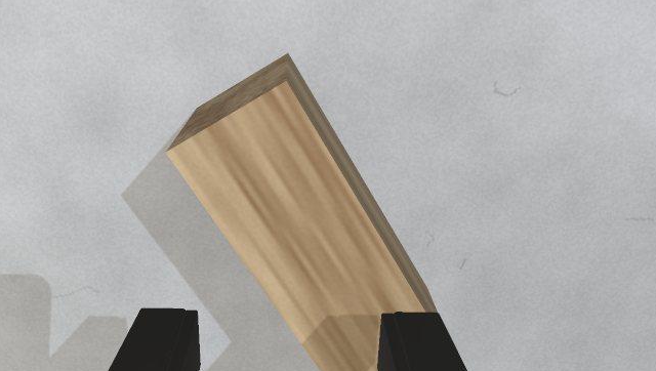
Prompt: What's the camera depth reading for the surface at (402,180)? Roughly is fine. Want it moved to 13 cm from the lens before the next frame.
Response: 14 cm

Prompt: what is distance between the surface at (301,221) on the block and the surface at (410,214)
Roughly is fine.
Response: 5 cm

